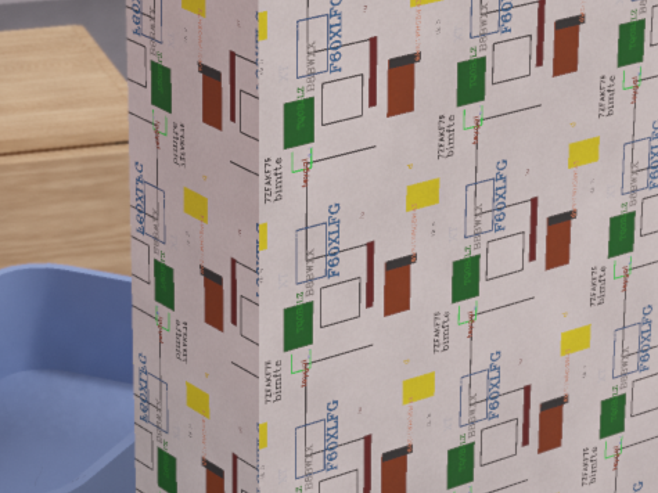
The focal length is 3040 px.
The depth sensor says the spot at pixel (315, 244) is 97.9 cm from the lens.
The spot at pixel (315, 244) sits 97.9 cm from the camera.
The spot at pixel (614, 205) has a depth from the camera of 105.6 cm.
